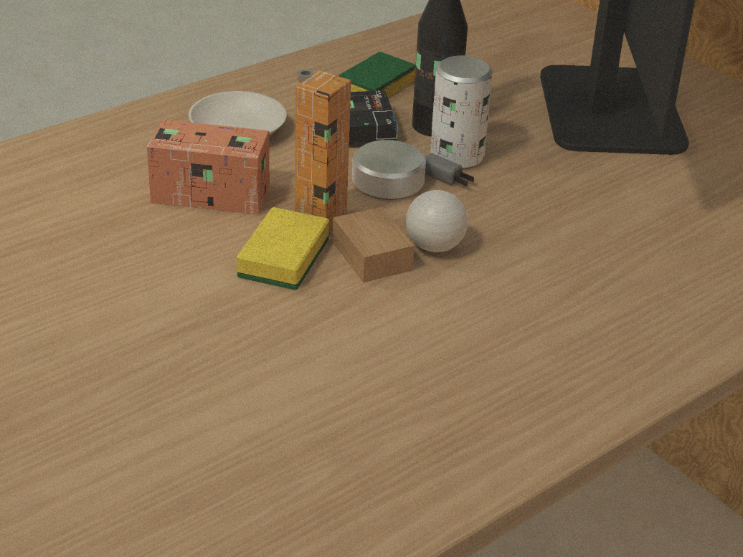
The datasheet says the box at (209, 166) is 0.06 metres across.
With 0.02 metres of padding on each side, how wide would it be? It works out to 0.1 metres.
